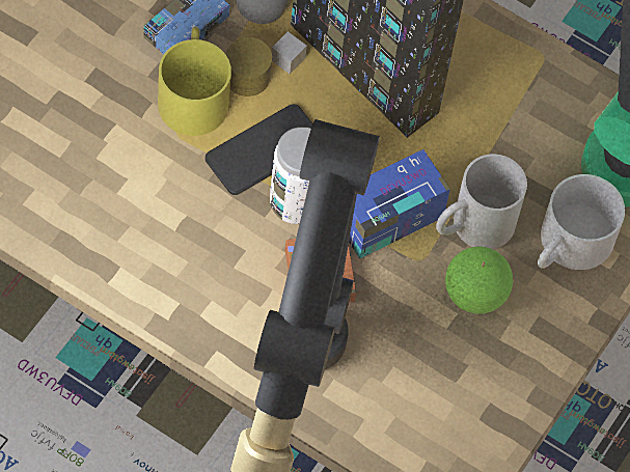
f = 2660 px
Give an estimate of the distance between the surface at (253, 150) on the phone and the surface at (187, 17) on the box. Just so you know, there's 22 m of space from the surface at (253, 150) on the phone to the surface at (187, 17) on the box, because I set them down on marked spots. About 0.2 m, going by the photo. Is 22 m a typo?
